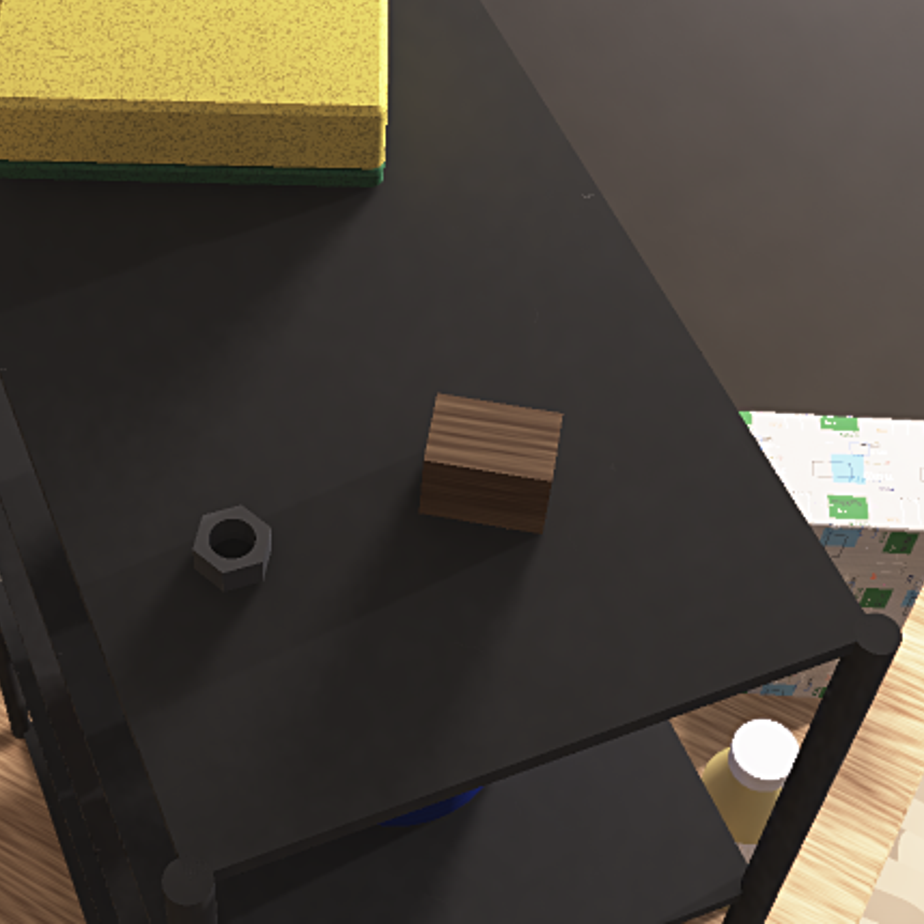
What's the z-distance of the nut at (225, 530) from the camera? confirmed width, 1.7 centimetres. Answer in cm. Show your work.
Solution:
True size = 1.7 cm (as stated)
Opposite edges: (194, 549), (270, 549)
Apparent size = 270 - 194 = 76 px
Focal length ≈ 2020 px
Distance = focal length * true size / apparent size = 2020 * 1.7 / 76 = 45.2 cm
